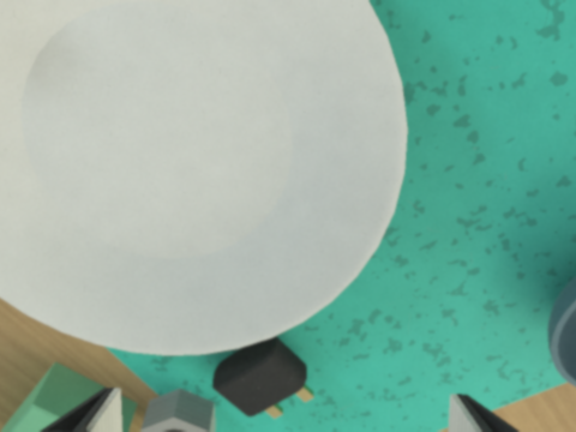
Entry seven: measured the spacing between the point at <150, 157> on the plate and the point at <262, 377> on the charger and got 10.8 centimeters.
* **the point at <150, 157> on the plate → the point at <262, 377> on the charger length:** 10.8 centimeters
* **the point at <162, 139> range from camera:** 17.8 centimeters
